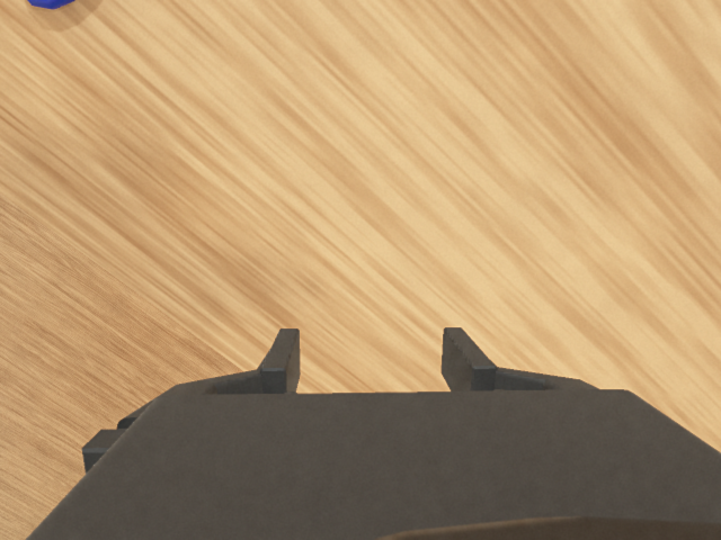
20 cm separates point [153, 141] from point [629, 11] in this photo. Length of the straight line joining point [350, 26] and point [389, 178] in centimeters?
6.1 cm
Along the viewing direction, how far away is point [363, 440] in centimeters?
4.5 cm
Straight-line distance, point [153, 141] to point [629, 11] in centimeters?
20 cm
